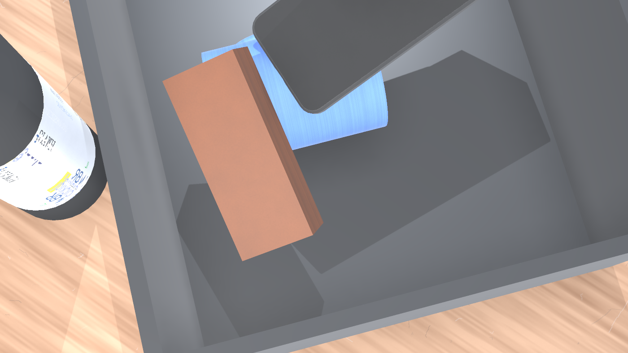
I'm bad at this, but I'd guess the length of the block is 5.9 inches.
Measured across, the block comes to 2.2 inches.
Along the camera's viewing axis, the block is 19.9 inches out.
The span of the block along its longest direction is 4.7 inches.
